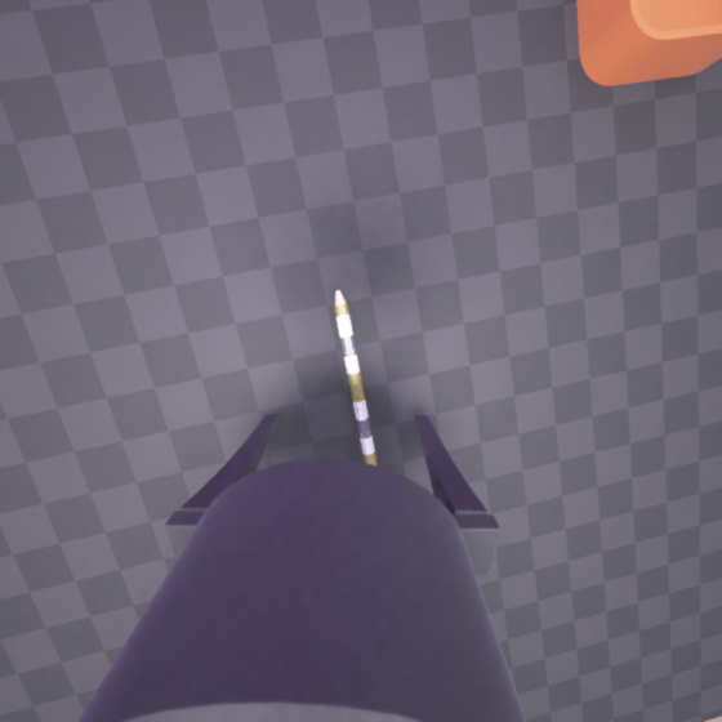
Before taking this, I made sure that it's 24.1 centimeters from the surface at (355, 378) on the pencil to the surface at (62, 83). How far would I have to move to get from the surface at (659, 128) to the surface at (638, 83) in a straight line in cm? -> 3.3 centimeters
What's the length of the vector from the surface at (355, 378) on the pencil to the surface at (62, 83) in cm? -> 24.1 centimeters
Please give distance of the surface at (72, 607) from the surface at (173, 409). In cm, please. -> 16.9 centimeters
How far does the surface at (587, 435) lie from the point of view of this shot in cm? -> 22.9 centimeters
